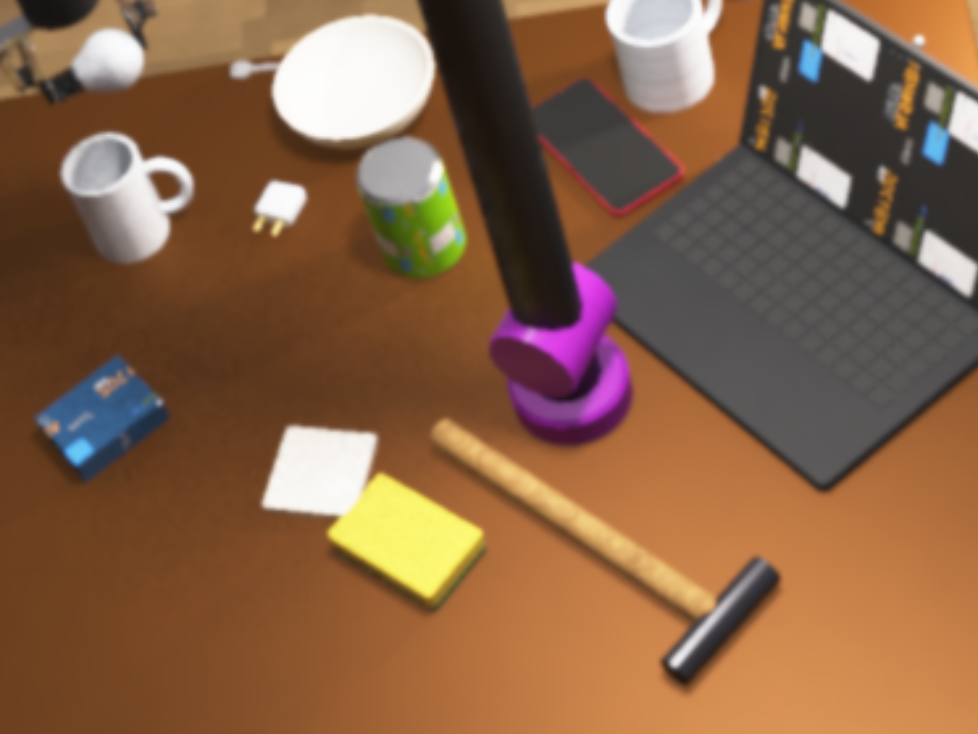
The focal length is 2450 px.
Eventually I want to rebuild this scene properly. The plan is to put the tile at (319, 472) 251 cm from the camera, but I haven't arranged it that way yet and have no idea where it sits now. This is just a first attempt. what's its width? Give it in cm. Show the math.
Depth ≈ 202.6 cm
Edges: (276, 468), (367, 478)
Size in pixels = √((367 - 276)² + (478 - 468)²) = 92 px
Physical size = depth · size in pixels / focal length = 202.6 · 92 / 2450 = 7.6 cm
